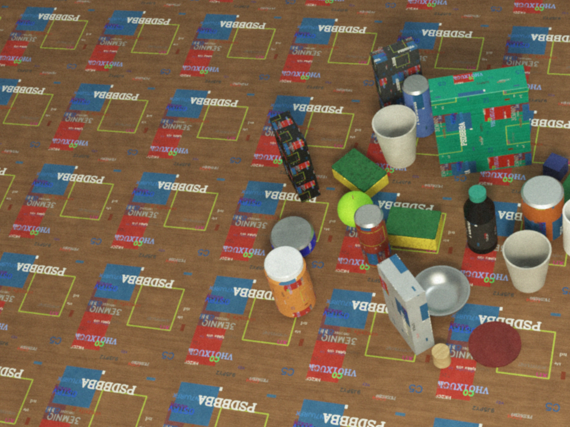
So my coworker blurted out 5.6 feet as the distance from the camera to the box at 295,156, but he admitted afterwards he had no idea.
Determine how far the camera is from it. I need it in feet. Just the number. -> 7.4
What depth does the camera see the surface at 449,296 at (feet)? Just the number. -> 7.1
